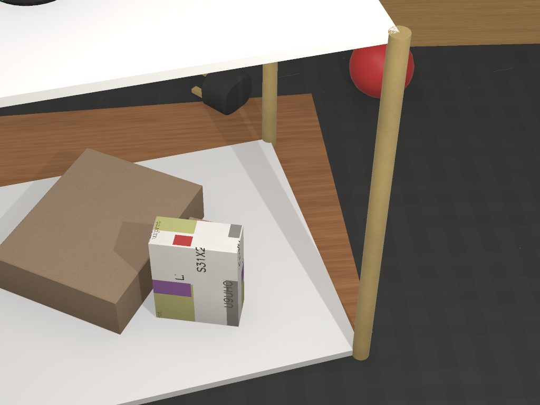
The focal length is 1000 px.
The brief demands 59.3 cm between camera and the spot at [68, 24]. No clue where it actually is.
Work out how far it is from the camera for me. Roughly 53.6 cm.
